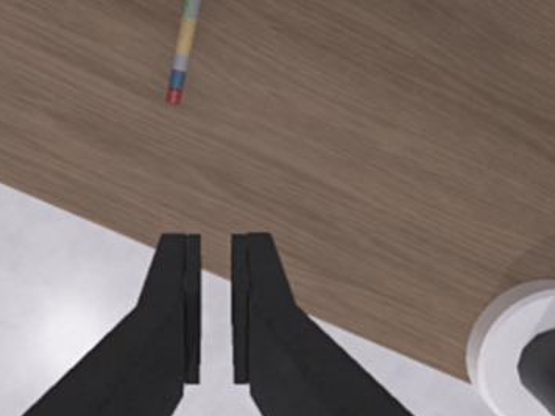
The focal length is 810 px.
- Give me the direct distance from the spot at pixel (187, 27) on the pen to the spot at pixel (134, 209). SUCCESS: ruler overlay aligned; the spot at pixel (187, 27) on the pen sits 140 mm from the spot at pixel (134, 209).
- 140 mm
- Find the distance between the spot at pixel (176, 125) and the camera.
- 593 mm
